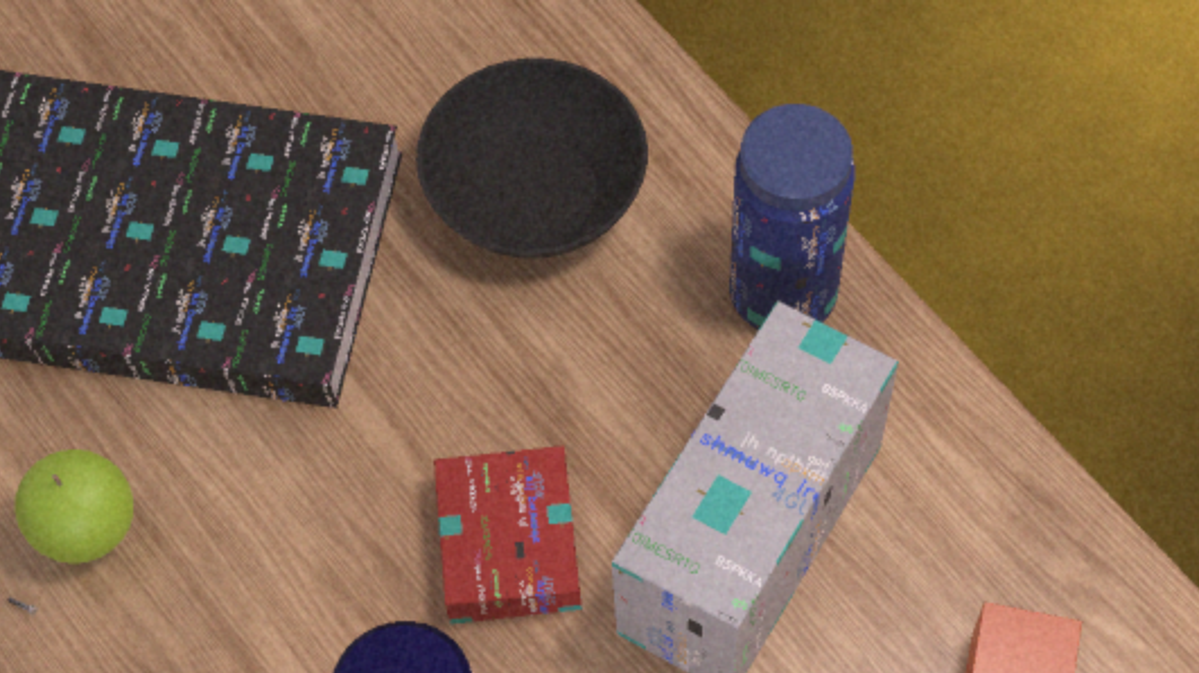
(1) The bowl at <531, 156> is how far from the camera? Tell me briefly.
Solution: It's 1.194 m away.
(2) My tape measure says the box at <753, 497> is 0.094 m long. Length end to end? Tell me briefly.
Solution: 0.094 m.
